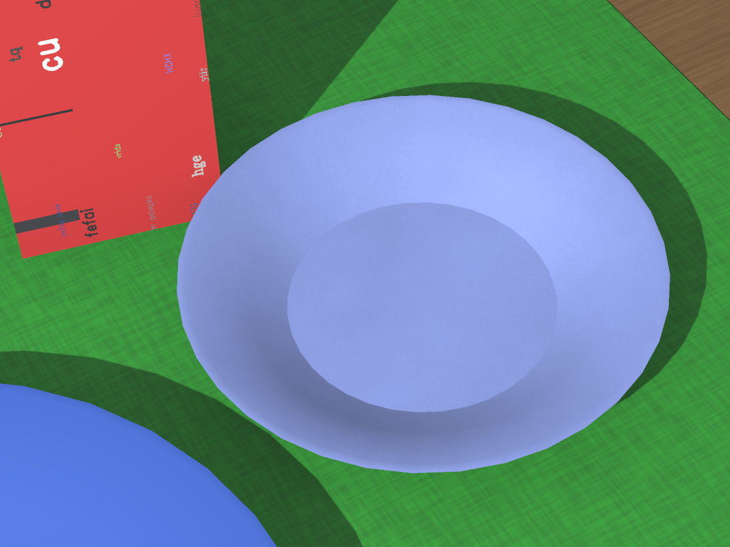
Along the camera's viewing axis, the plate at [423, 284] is 23.4 inches out.
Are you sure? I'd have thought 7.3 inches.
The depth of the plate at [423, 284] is 23.4 inches.
